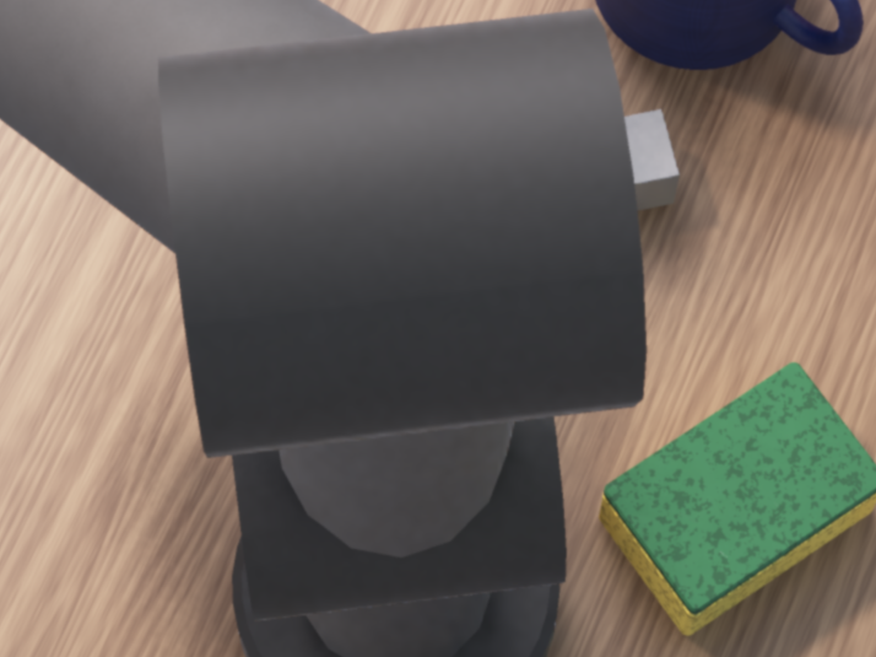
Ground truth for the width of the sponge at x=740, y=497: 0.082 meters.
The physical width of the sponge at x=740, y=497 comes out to 0.082 meters.
